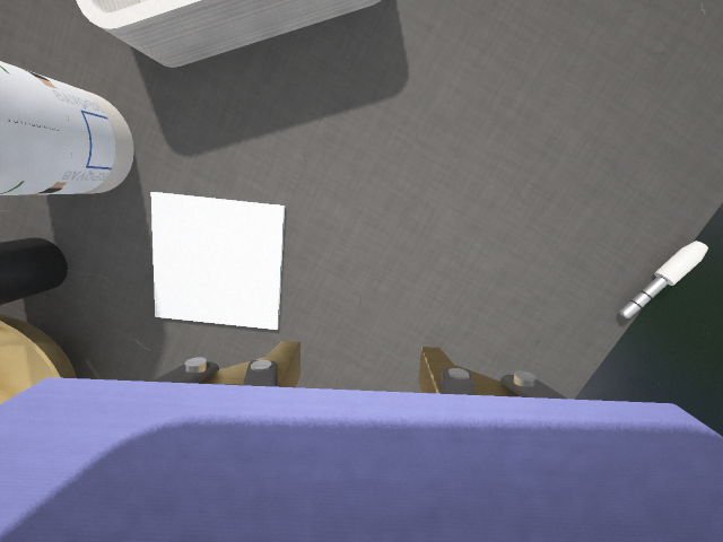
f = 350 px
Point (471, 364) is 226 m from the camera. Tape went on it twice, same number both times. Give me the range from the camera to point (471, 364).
226 m can't be right. It looks like about 226 mm.
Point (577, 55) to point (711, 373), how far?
215 mm
